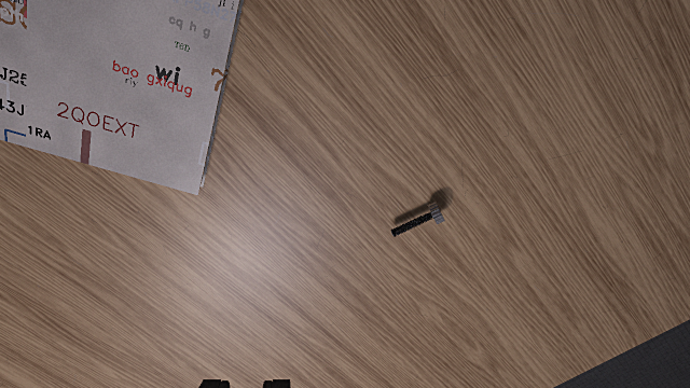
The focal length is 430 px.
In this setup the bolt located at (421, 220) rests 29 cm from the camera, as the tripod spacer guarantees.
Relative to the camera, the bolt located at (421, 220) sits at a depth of 29 cm.
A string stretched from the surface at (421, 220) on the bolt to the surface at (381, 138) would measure 6 cm.
